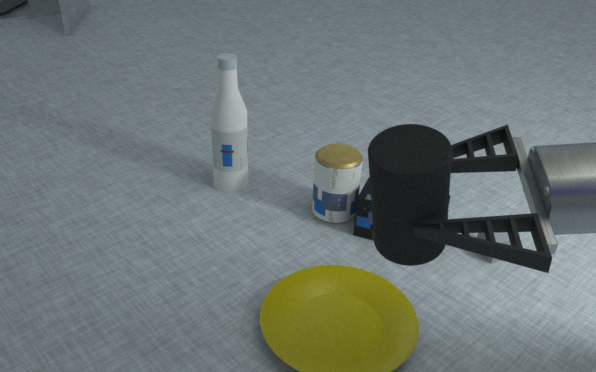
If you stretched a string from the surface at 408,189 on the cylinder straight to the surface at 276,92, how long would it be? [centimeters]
106.8 centimeters
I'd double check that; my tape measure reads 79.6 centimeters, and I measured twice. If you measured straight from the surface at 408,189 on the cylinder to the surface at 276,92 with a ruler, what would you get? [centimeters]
79.6 centimeters
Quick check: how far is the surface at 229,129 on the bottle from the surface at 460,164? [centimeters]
45.4 centimeters
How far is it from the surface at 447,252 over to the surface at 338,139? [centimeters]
28.2 centimeters
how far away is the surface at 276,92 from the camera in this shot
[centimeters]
100.9 centimeters
